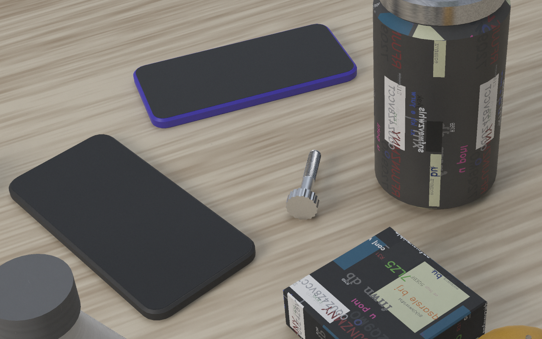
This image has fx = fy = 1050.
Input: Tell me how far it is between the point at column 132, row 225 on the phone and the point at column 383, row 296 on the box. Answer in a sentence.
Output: From the point at column 132, row 225 on the phone to the point at column 383, row 296 on the box it is 16.6 cm.
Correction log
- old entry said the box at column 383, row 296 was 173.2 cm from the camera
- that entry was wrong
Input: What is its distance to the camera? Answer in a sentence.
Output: The box at column 383, row 296 is at a depth of 53.4 cm.
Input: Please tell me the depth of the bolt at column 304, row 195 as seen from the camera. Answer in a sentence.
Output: The bolt at column 304, row 195 sits 61.3 cm from the camera.
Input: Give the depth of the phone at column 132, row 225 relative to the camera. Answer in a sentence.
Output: The phone at column 132, row 225 is at a depth of 61.9 cm.
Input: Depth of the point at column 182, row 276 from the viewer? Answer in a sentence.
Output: The depth of the point at column 182, row 276 is 58.3 cm.
